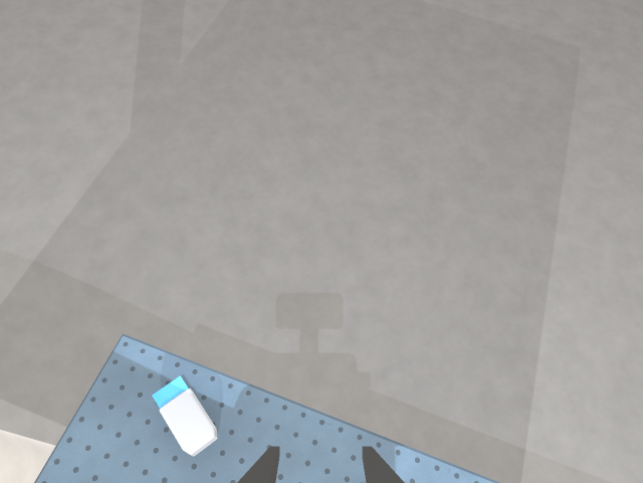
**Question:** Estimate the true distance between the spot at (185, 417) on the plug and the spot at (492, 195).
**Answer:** Close to 127.7 centimeters.

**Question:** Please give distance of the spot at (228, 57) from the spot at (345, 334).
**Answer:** roughly 101.7 centimeters

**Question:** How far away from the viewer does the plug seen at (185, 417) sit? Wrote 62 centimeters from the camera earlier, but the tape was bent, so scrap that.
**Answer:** Approximately 33.5 centimeters.

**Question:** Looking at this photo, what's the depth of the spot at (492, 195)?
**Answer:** Depth: 143.4 centimeters.

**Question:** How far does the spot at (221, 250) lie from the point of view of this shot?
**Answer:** It's roughly 128.2 centimeters from the lens.

